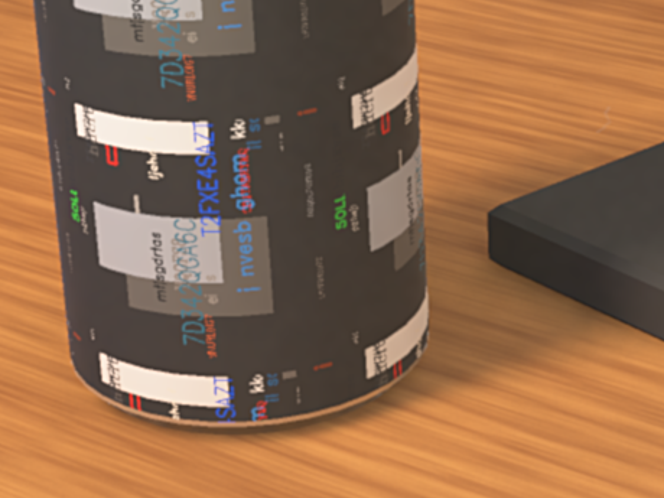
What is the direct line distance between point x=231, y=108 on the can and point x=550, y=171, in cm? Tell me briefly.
About 15.9 centimetres.
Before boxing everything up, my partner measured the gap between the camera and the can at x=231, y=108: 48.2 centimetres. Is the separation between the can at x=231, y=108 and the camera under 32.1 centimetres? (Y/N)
N
